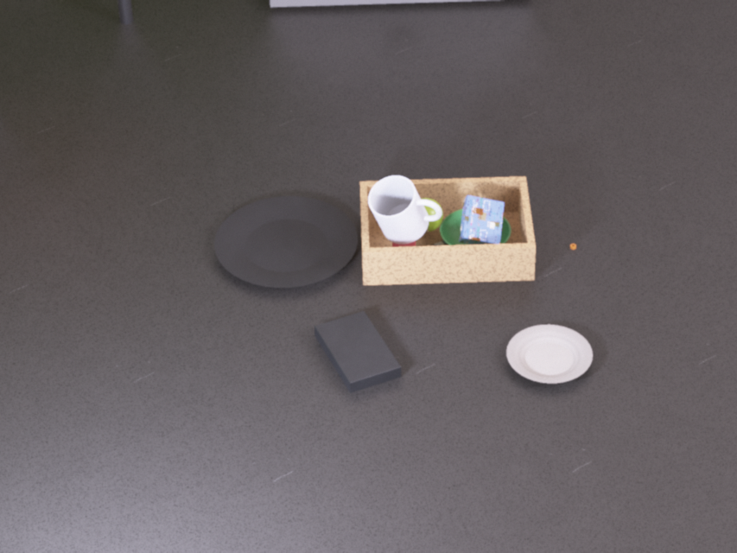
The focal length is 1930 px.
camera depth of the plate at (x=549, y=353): 323cm.
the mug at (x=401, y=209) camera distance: 342cm.
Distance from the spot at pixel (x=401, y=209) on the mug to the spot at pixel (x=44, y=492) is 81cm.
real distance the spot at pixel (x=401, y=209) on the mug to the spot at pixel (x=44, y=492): 81cm.
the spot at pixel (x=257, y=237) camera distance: 340cm.
